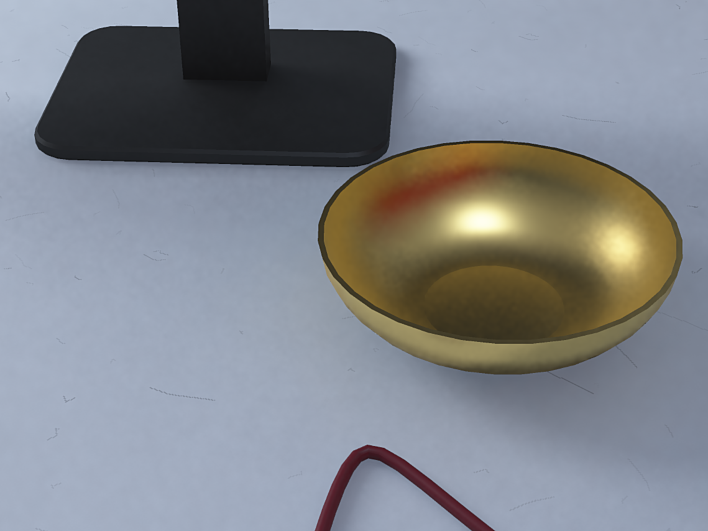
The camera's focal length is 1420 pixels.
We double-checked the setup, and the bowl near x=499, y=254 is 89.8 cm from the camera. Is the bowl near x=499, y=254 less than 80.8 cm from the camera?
No

